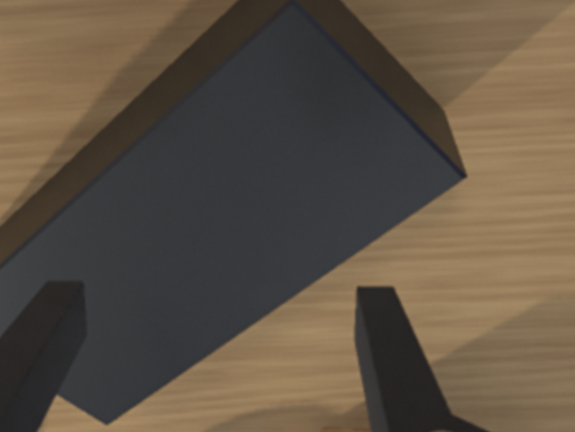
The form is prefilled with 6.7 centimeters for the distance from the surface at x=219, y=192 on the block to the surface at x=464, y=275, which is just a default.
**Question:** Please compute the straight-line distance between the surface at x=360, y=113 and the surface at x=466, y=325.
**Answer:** Roughly 10.1 centimeters.

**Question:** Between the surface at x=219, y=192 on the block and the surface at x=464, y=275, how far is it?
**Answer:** Roughly 8.8 centimeters.

